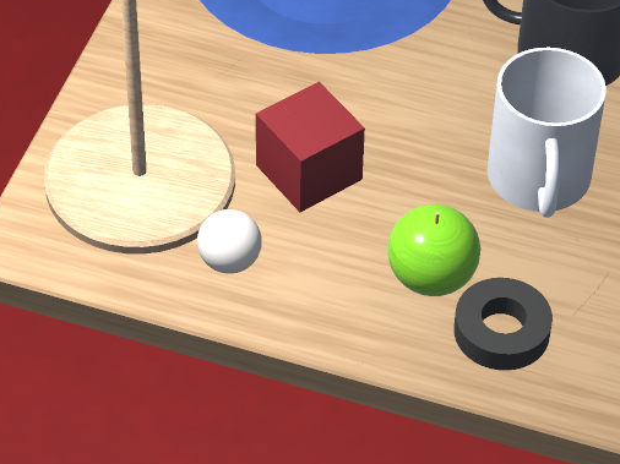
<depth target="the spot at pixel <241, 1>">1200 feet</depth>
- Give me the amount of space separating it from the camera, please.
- That 1200 feet doesn't fit this picture. I'd estimate 5.8 feet.
